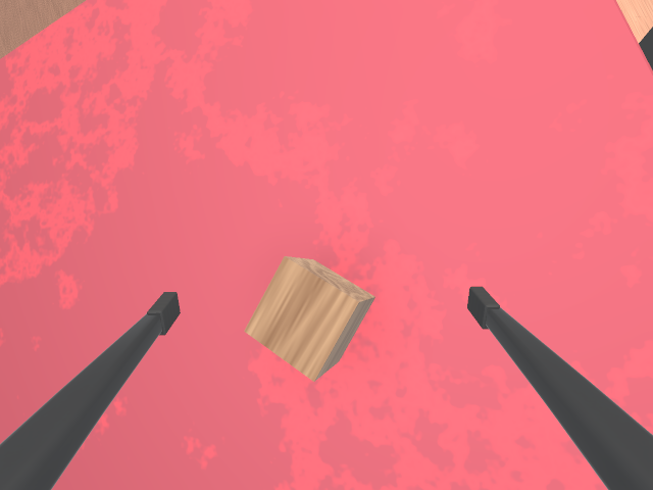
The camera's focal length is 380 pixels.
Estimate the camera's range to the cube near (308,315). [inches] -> 6.5 inches
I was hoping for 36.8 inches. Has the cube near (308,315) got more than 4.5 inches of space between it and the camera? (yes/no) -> yes
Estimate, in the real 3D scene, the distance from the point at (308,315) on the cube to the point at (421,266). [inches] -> 2.6 inches
